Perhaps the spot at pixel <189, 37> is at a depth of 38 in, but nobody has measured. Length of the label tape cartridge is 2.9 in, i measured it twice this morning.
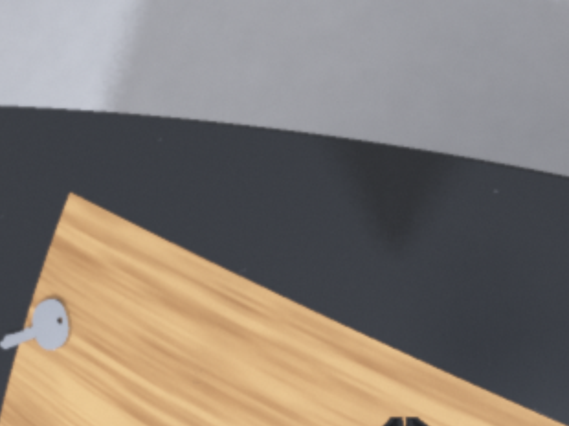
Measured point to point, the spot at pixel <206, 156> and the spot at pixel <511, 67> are 28 in apart.
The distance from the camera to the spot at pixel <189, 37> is 41 in.
